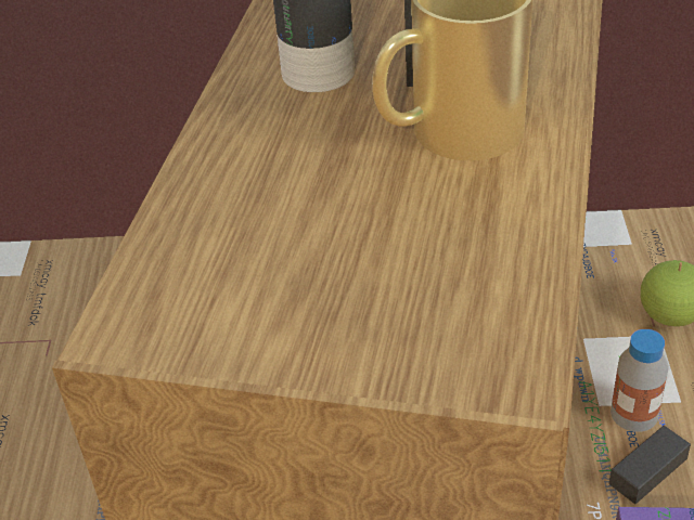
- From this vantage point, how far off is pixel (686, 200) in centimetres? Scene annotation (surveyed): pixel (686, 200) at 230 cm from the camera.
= 230
